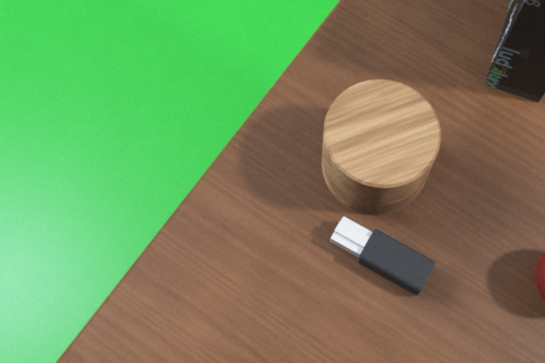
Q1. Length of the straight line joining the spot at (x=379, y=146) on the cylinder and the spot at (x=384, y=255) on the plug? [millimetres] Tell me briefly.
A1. Just about 49 mm.

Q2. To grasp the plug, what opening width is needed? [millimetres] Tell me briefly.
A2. 17 mm or so.

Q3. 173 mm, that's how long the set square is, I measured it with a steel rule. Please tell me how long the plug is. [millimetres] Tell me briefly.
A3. I'd say 45 mm.

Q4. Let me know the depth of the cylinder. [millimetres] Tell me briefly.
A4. About 323 mm.

